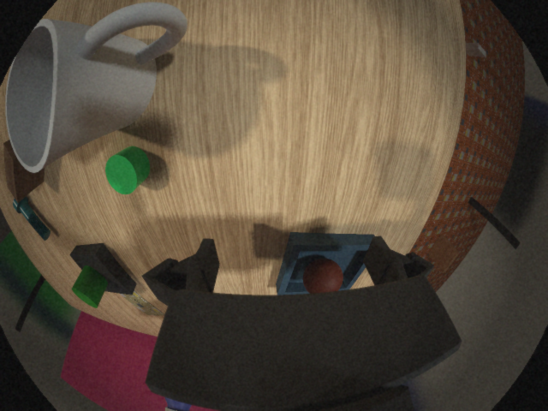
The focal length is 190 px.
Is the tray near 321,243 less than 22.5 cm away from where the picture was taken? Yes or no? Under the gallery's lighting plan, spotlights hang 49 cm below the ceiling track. Yes.
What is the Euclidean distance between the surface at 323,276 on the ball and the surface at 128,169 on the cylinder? 17.3 cm.
